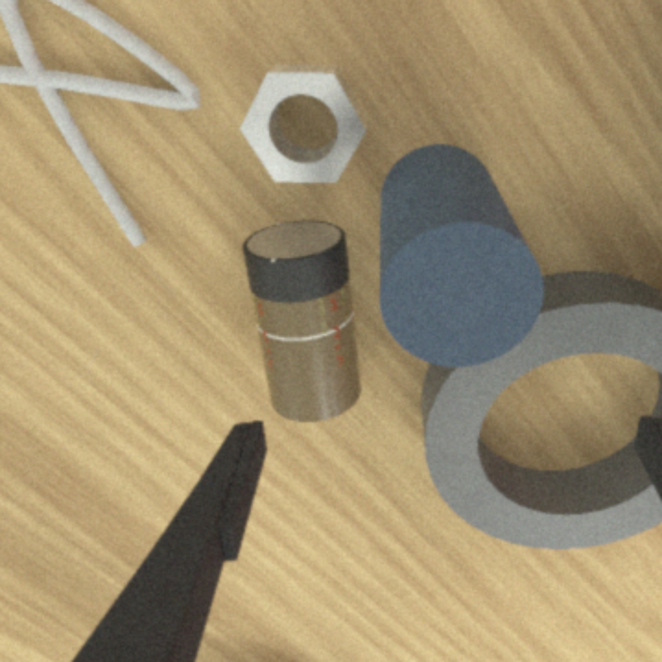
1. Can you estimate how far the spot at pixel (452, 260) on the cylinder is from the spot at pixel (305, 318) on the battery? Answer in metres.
Approx. 0.066 metres
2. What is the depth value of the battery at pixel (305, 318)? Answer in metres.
Approx. 0.192 metres
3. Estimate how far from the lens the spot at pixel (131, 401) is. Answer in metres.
Approx. 0.256 metres
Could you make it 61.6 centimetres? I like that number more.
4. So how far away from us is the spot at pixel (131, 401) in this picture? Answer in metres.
Approx. 0.256 metres
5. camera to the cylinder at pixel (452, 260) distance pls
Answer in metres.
Approx. 0.138 metres
